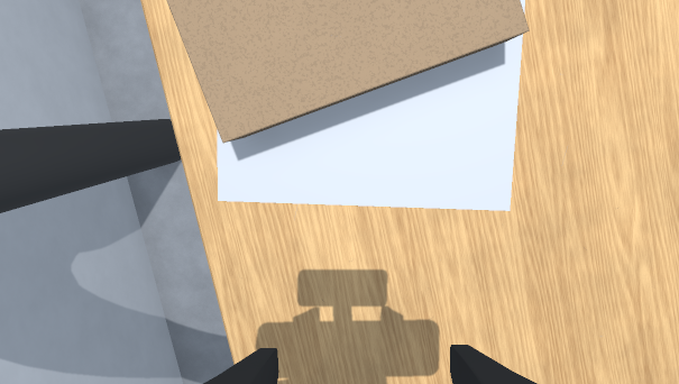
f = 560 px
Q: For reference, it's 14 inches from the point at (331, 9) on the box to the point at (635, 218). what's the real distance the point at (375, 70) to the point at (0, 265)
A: ~26.3 inches
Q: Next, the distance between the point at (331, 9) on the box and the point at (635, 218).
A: 14 inches
